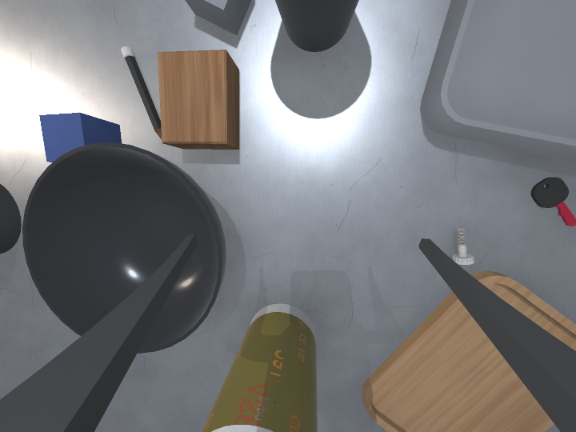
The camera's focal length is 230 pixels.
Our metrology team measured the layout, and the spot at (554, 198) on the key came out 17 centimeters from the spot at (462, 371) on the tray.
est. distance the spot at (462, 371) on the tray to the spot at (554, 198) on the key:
17 centimeters.
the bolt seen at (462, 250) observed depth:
18.9 centimeters.
